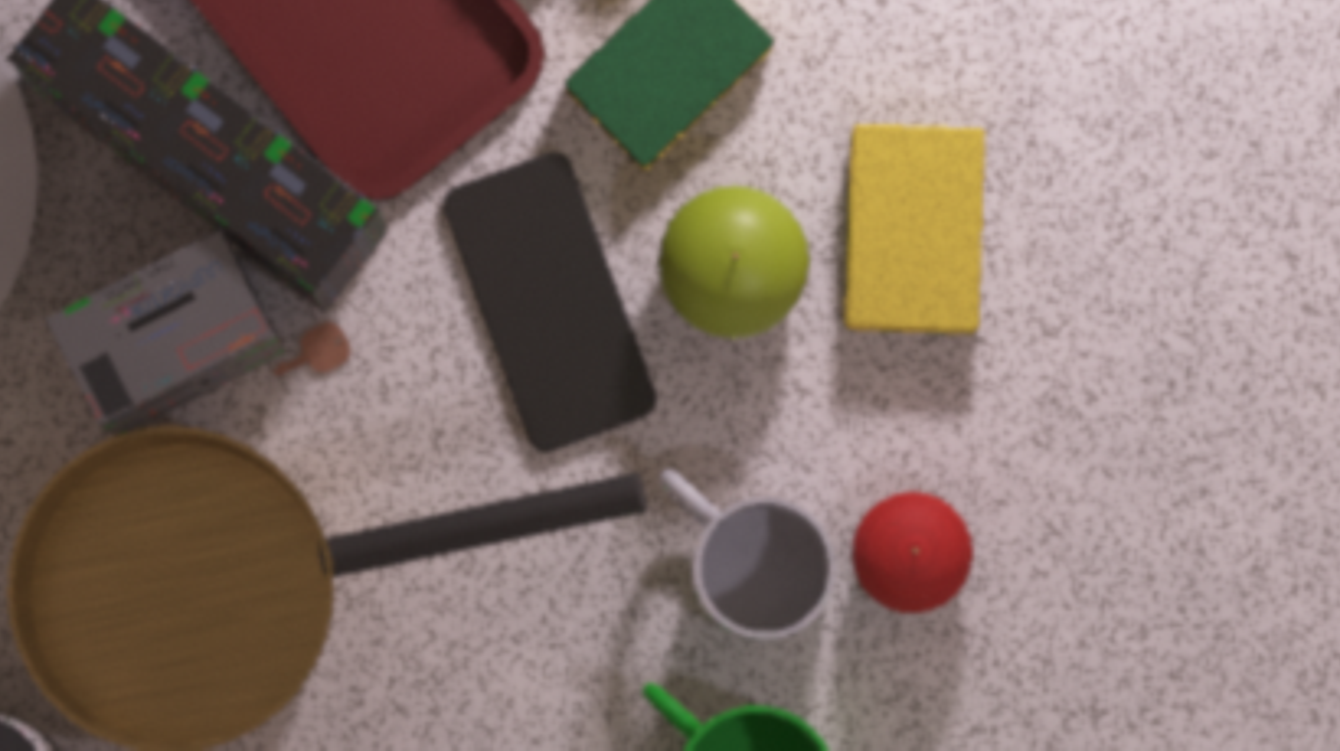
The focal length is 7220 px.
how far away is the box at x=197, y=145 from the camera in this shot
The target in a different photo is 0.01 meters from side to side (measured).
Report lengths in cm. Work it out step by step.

Actual span: about 5.7 cm
Opposite edges: (164, 187), (232, 99)
Apparent span = sqrt((232 - 164)^2 + (187 - 99)^2) = 111 px
Distance = focal length * actual span / apparent span = 7220 * 5.7 / 111 = 370.8 cm
